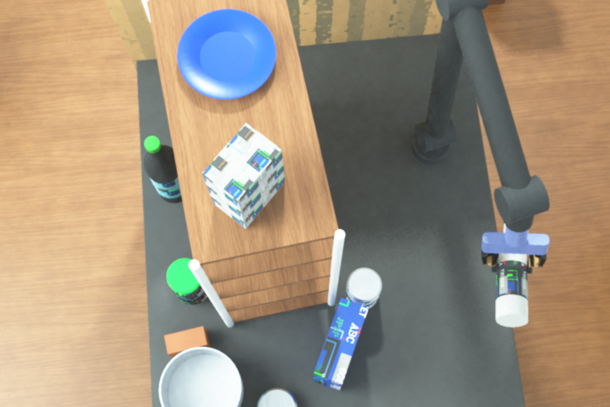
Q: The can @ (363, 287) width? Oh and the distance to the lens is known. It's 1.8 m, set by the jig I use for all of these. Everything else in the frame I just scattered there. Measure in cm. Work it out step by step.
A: Depth = 180.0 cm (your figure)
Edge pixels: (347, 279), (379, 292)
Size in pixels = √((379 - 347)² + (292 - 279)²) = 35 px
Focal length ≈ 880 px
Physical size = depth × size in pixels / focal length = 180.0 × 35 / 880 = 7.2 cm
